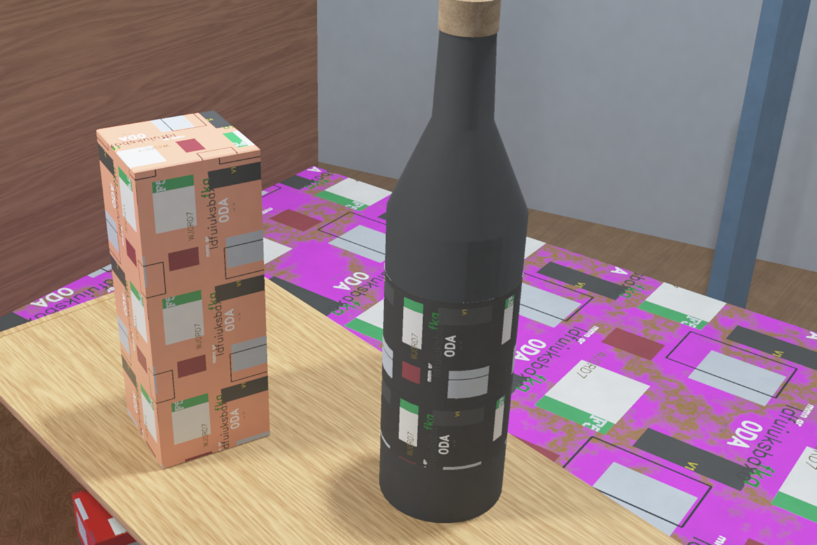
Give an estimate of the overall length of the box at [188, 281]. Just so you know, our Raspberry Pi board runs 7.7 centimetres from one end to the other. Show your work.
Depth ≈ 66.5 cm
Endpoints: (175, 117), (212, 452)
Apparent size = √((212 − 175)² + (452 − 117)²) = 337 px
Focal length ≈ 1100 px
Real size = depth × apparent size ÷ focal length = 66.5 × 337 ÷ 1100 = 20.4 cm
